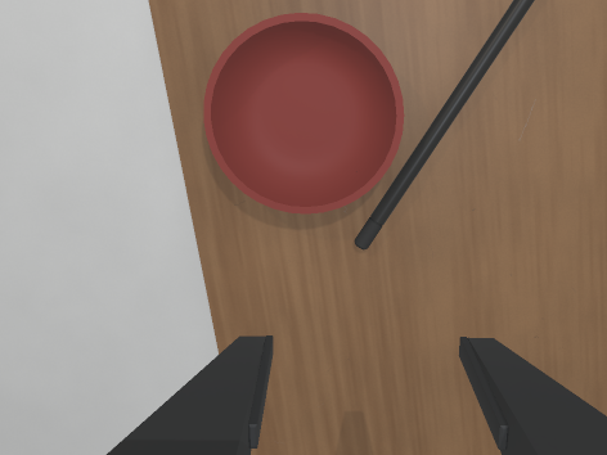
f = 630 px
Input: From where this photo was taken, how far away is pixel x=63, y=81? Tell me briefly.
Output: 27.2 centimeters or so.
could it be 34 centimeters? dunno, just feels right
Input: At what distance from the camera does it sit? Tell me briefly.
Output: 27.2 centimeters from the camera.
